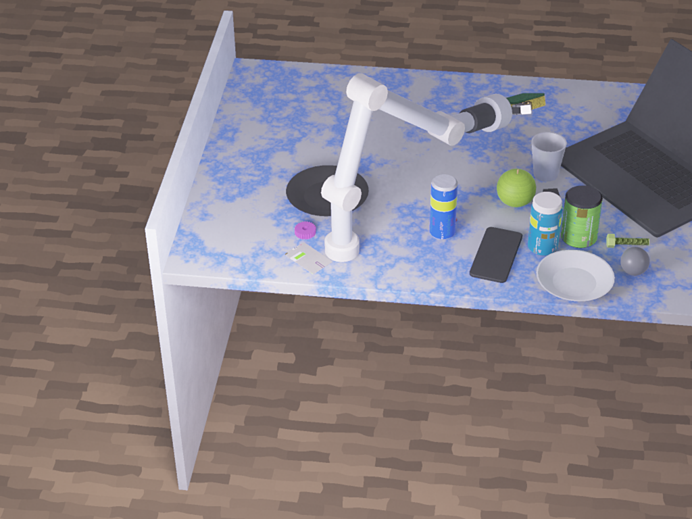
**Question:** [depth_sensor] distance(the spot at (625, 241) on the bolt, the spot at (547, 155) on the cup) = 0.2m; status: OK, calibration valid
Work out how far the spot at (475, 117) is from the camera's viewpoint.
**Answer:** roughly 2.33m

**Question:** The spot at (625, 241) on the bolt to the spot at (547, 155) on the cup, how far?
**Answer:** 0.2m

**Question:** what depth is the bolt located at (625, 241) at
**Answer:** roughly 2.25m

